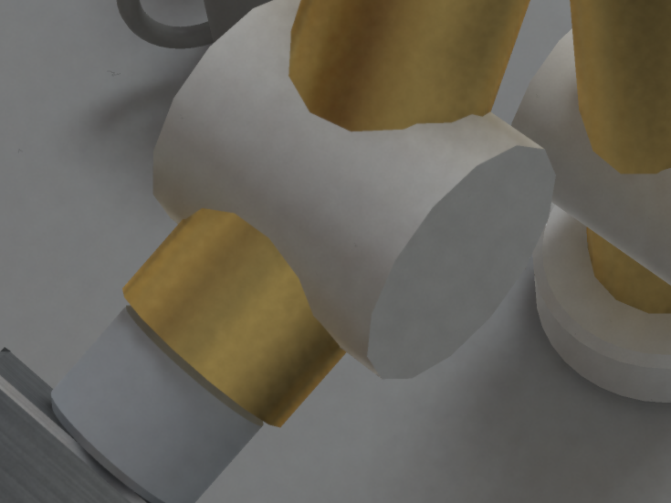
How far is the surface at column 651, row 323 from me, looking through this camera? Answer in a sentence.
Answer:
It's 113.1 cm away.
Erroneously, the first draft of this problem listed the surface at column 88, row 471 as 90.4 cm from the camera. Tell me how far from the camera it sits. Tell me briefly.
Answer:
84.1 cm or so.
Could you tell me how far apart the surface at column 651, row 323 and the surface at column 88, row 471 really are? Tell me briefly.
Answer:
About 35.4 cm, straight-line.
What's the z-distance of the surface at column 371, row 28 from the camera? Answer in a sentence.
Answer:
I'd say 81 cm.
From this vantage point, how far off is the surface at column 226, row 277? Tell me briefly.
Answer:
83.2 cm.
